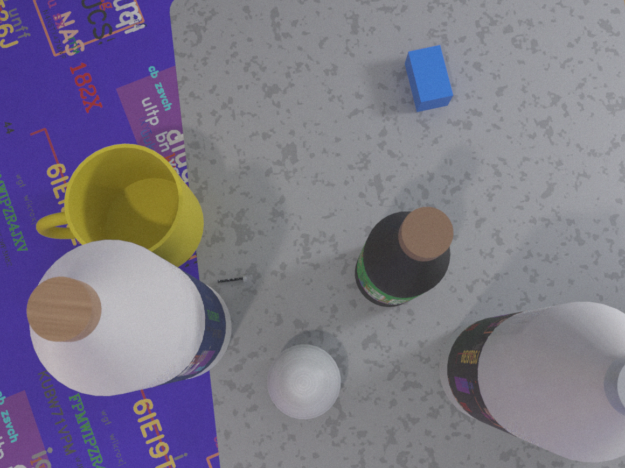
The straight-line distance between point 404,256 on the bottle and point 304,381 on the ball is 17.7cm.
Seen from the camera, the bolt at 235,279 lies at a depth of 64.7cm.
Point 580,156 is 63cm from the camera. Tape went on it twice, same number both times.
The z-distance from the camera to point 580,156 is 63cm.
